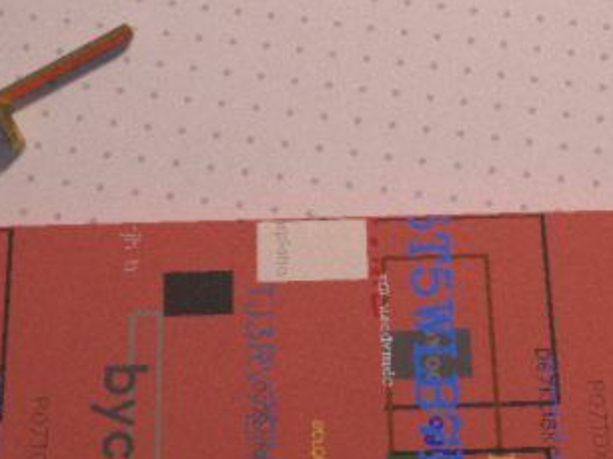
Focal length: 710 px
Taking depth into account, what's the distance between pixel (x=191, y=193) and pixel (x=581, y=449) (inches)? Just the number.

4.3

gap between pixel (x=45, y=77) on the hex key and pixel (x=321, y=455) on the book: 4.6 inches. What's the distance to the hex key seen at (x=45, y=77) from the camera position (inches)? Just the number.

7.4

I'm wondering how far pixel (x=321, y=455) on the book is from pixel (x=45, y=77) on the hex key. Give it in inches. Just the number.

4.6

